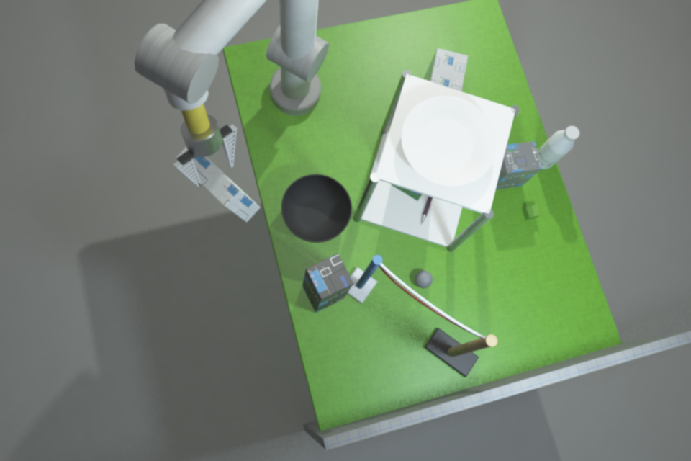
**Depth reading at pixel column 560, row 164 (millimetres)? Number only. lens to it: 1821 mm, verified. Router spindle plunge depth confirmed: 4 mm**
1821

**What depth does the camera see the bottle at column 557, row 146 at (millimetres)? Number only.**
1172

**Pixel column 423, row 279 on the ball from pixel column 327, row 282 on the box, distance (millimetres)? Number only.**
220

